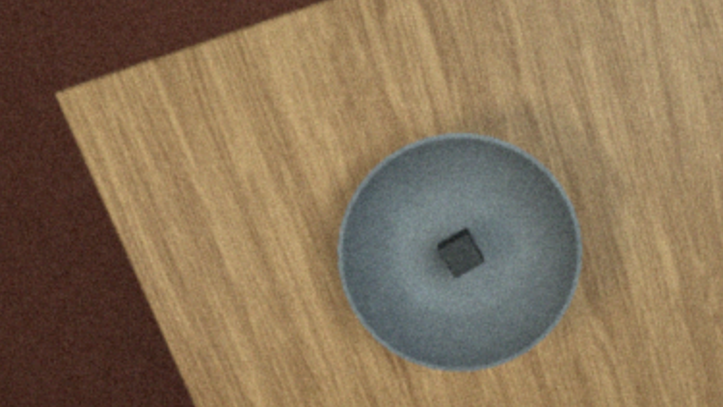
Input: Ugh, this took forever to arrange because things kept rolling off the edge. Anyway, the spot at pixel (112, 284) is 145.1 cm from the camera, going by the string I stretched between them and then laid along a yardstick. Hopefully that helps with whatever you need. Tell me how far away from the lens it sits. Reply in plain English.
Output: Relative to the camera, the spot at pixel (112, 284) sits at a depth of 145.1 cm.
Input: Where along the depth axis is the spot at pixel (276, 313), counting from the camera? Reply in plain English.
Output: The camera sees the spot at pixel (276, 313) at a depth of 47.5 cm.
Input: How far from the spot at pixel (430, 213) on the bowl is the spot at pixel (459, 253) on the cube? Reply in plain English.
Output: Measured in 3D, the distance from the spot at pixel (459, 253) on the cube to the spot at pixel (430, 213) on the bowl is 4 cm.
